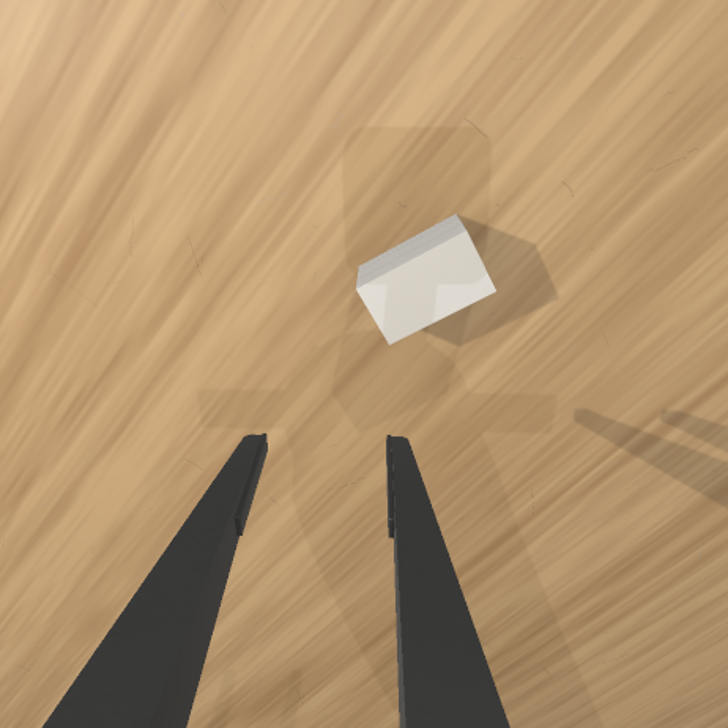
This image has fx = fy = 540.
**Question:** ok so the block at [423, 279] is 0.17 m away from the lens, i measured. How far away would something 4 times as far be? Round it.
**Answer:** 0.68 m

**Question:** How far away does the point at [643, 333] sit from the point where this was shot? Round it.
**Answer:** 0.2 m

